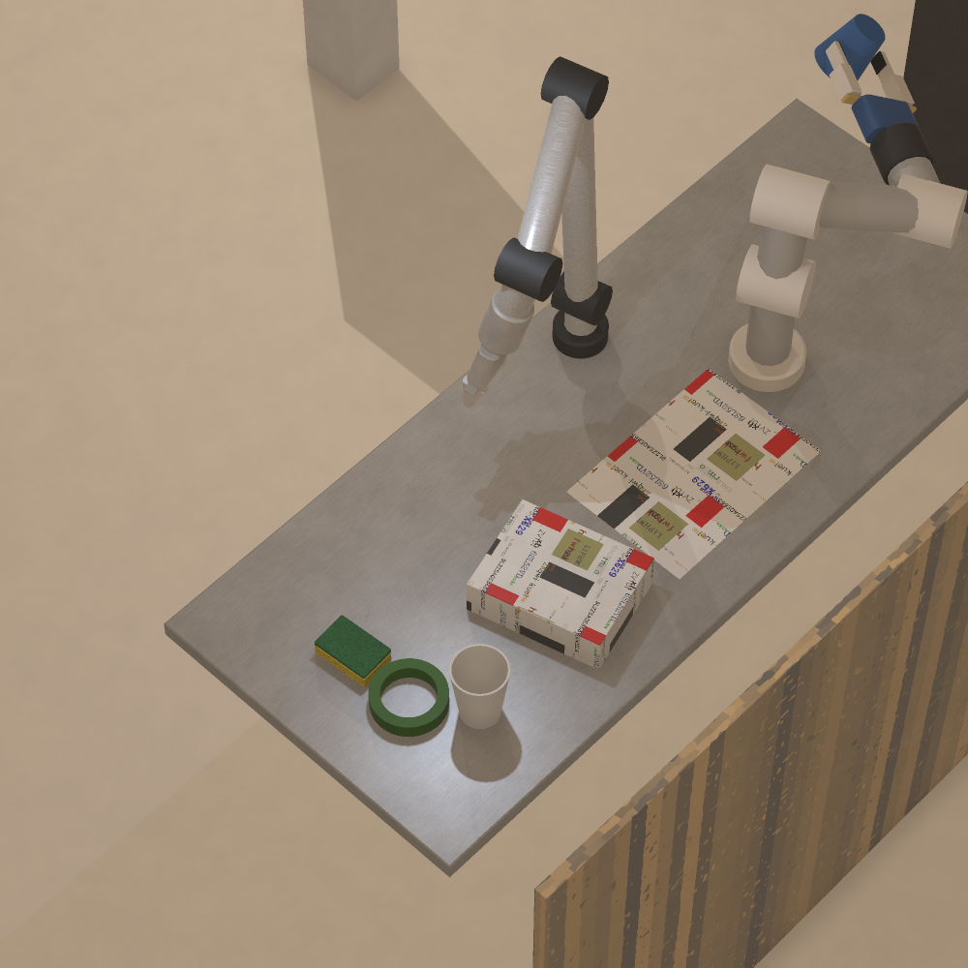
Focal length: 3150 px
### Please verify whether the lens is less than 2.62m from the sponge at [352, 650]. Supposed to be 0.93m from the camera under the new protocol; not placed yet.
no

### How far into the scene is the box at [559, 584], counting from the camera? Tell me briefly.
That's 4.19m.

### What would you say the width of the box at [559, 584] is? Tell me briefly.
Close to 0.21m.

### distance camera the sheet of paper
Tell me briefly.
Depth: 4.37m.

